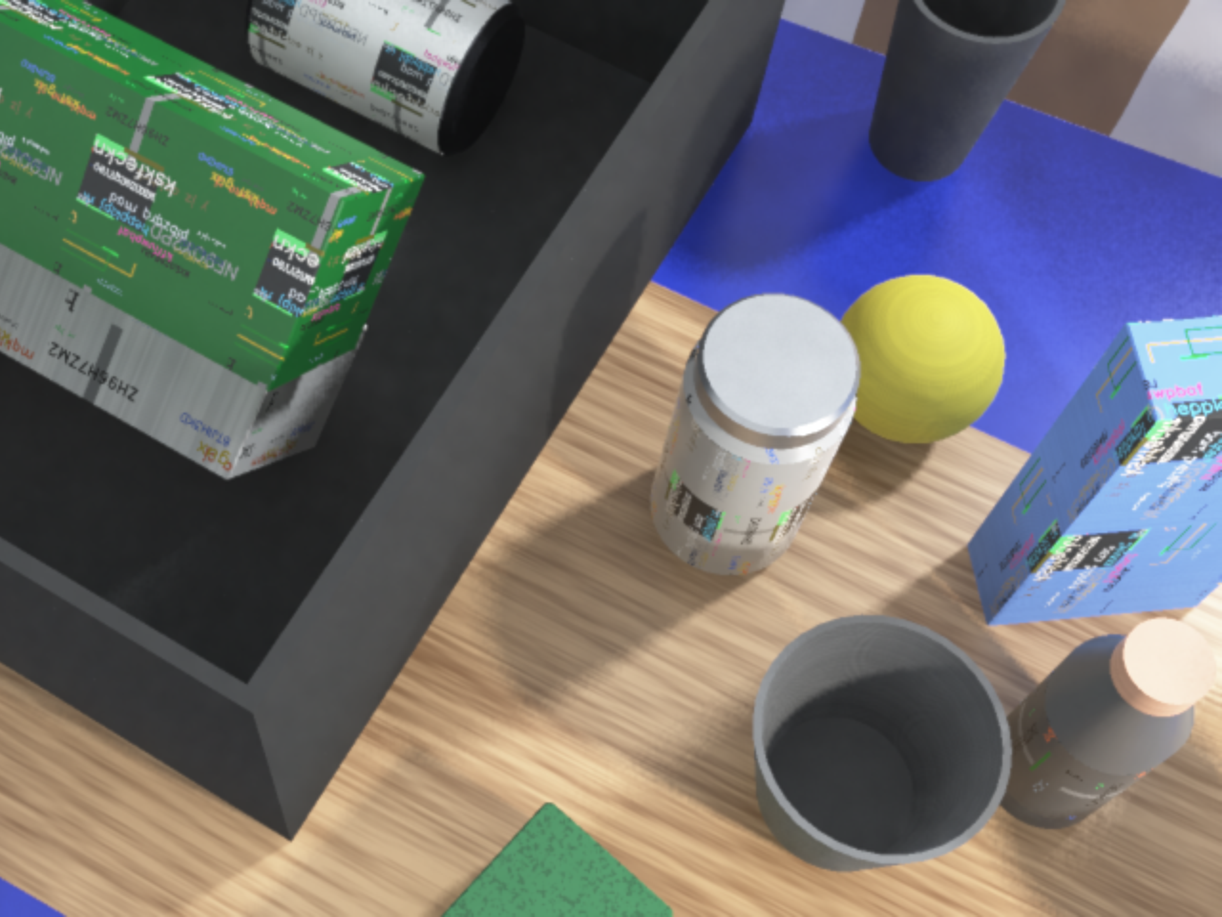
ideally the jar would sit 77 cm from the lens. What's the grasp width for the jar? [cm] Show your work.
Depth ≈ 64.8 cm
Endpoints: (677, 398), (825, 469)
Span in pixels = sqrt((825 - 677)^2 + (469 - 398)^2) = 164 px
Focal length ≈ 1770 px
Physical span = depth * span in pixels / focal length = 64.8 * 164 / 1770 = 6.0 cm
